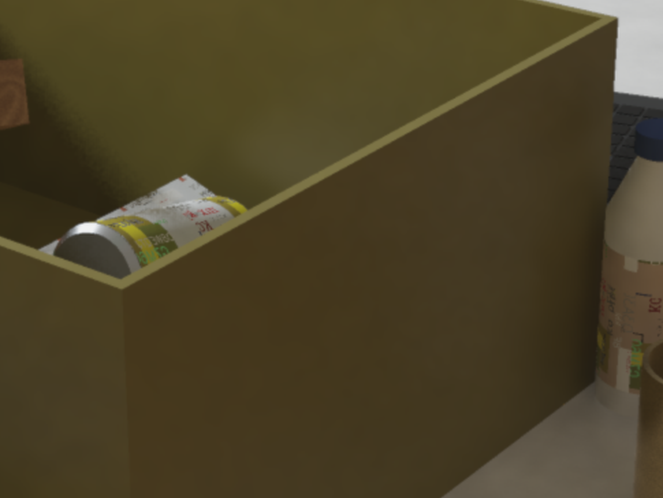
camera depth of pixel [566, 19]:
47 in
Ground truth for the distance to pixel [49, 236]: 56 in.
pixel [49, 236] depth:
56 in
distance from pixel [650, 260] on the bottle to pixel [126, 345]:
15 in
